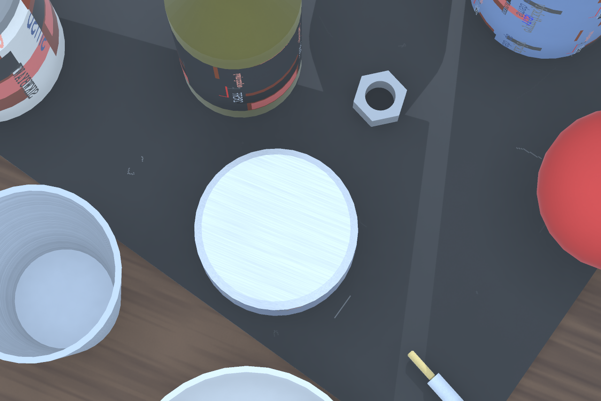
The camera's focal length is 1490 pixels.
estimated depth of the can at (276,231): 77.1 centimeters
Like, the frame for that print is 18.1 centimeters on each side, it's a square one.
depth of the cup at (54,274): 80 centimeters
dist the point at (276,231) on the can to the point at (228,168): 4.2 centimeters
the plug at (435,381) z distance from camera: 78.3 centimeters
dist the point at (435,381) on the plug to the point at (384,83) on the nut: 16.2 centimeters
